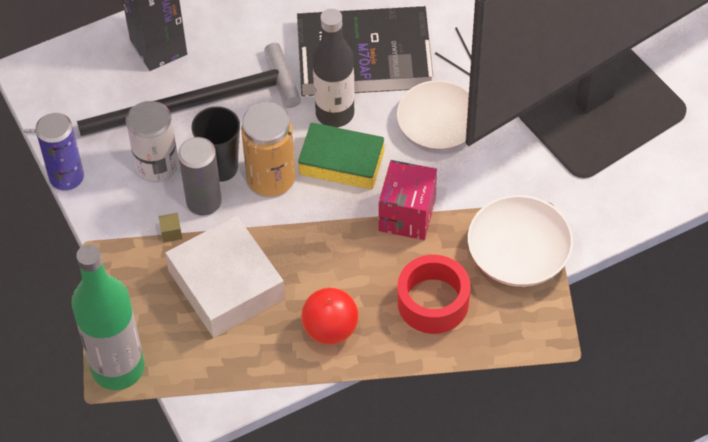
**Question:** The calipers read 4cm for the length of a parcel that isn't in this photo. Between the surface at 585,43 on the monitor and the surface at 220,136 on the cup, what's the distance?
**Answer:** 56cm

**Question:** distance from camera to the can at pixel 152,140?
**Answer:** 266cm

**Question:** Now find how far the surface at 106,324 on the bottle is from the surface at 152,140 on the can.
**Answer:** 36cm

